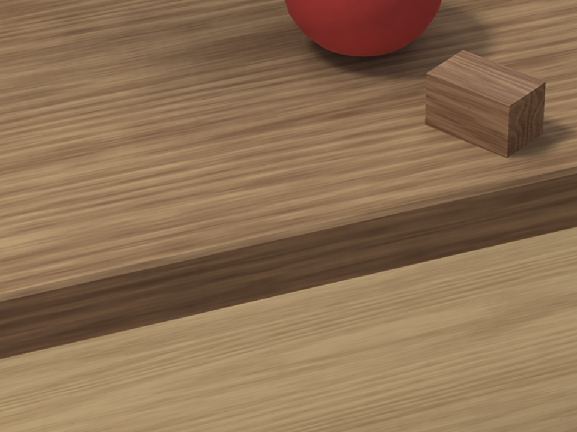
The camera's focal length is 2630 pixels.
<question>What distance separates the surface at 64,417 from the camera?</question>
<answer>217.9 cm</answer>
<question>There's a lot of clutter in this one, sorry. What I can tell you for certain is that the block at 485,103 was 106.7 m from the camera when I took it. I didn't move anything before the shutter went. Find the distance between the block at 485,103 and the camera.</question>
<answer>106.7 m can't be right. It looks like about 106.7 cm.</answer>
